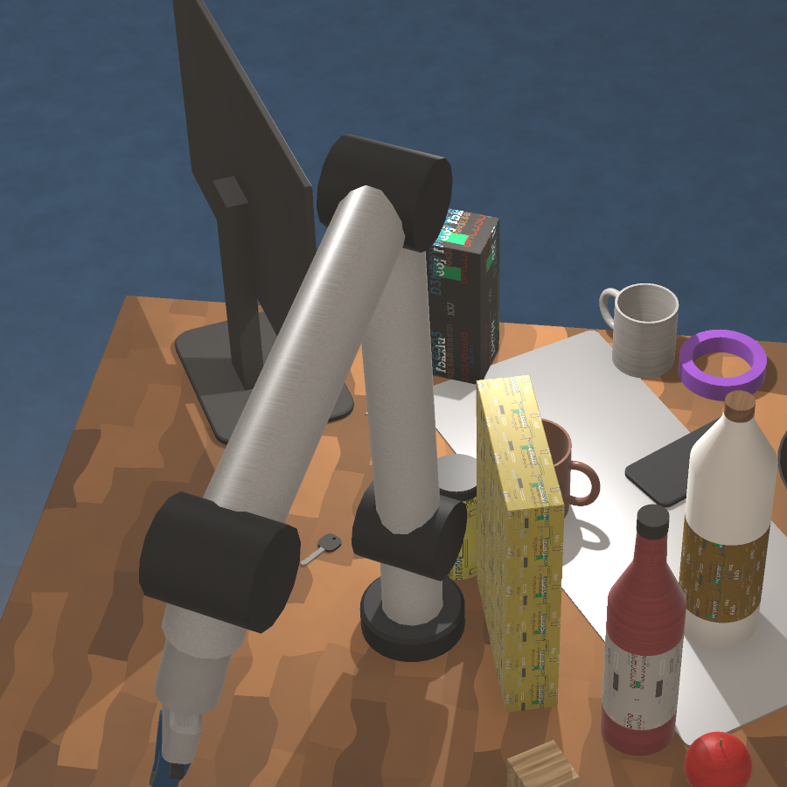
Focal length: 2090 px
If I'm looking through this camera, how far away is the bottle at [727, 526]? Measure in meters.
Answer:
2.09 metres
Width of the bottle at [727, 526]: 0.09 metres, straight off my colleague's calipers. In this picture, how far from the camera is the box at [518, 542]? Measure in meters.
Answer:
2.1 metres
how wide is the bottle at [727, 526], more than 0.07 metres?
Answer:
Yes
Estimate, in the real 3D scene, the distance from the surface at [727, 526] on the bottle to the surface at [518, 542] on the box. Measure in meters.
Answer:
0.25 metres
